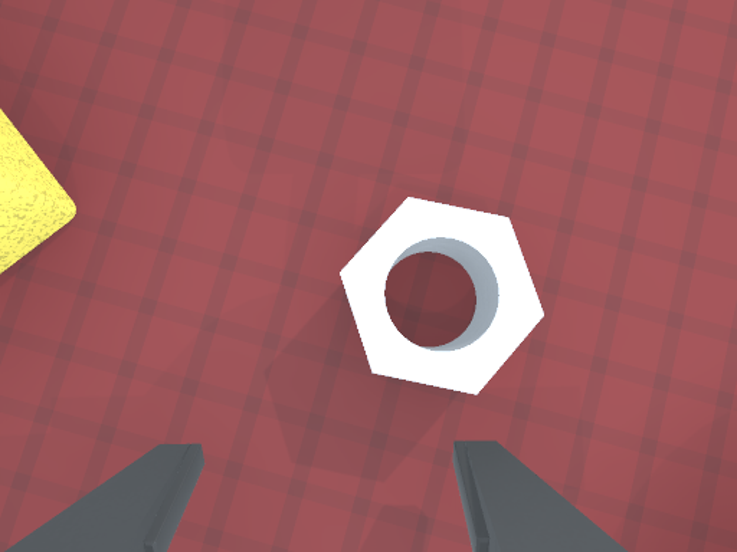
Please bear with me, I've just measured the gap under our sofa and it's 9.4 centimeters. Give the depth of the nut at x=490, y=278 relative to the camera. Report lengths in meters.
0.106 m.
